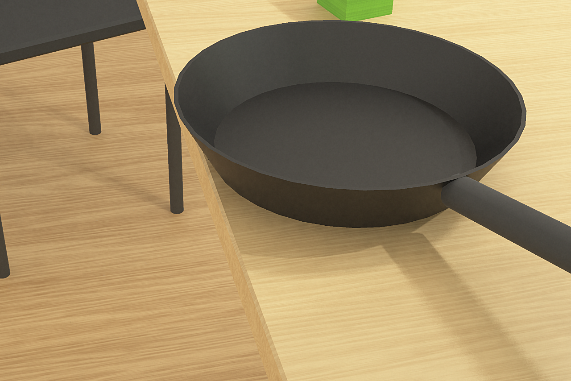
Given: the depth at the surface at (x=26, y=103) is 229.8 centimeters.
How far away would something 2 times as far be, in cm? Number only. 459.6
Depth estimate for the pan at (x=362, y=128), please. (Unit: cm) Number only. 67.9
